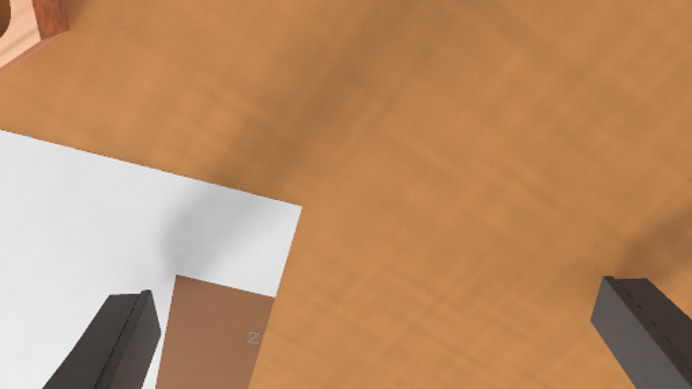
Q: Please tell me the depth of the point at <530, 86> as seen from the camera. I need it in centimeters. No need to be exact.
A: 9 centimetres
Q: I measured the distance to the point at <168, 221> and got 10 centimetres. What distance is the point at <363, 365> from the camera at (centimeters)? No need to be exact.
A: 12 centimetres
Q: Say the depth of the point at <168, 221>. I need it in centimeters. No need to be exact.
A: 10 centimetres
